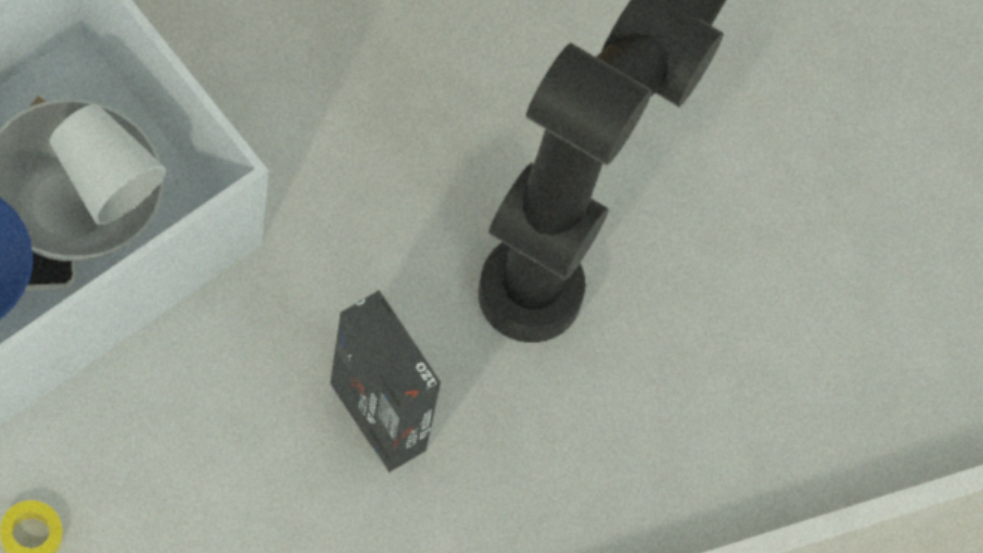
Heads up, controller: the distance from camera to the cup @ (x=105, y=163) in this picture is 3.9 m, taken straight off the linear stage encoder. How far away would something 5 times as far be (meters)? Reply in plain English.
It works out to 19.5 m.

